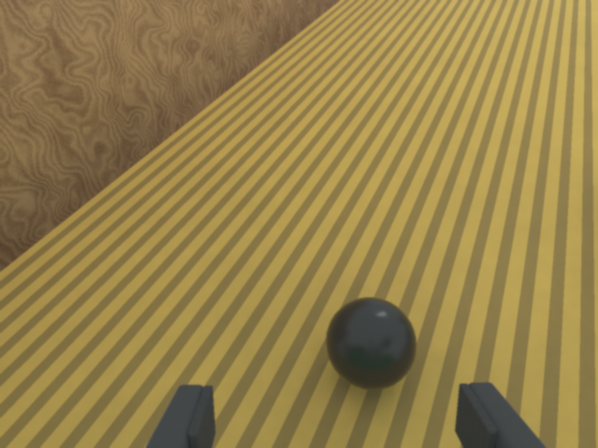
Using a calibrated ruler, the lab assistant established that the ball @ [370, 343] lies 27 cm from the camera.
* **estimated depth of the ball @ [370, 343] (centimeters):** 27
